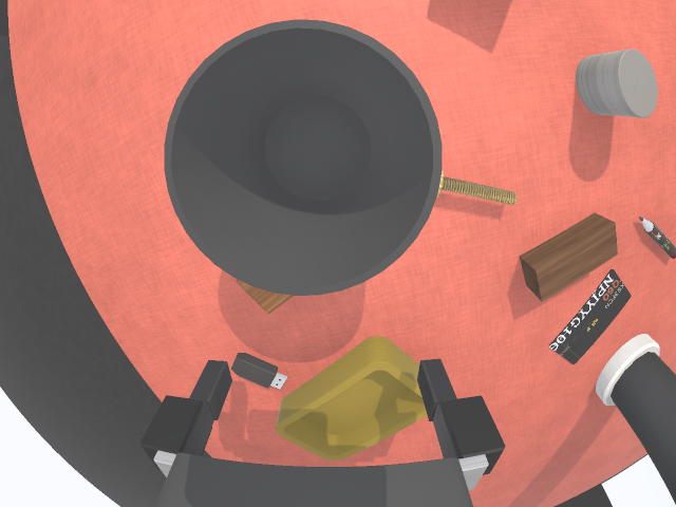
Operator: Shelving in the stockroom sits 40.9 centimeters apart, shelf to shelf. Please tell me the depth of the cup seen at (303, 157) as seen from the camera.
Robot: 16.5 centimeters
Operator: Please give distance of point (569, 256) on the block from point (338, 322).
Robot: 16 centimeters
